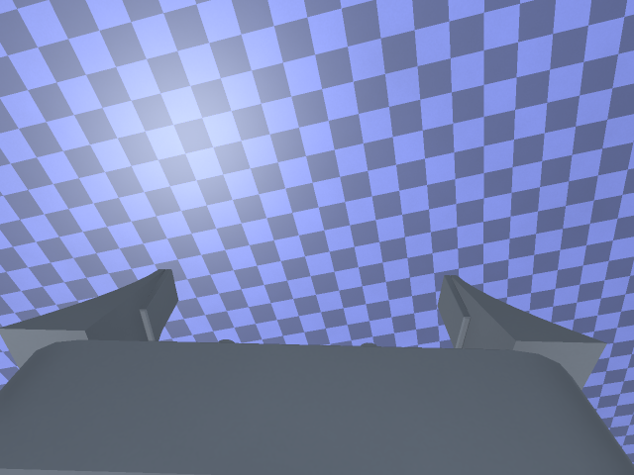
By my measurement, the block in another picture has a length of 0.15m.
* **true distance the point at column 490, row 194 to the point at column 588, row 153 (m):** 0.051
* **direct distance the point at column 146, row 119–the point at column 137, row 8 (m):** 0.046
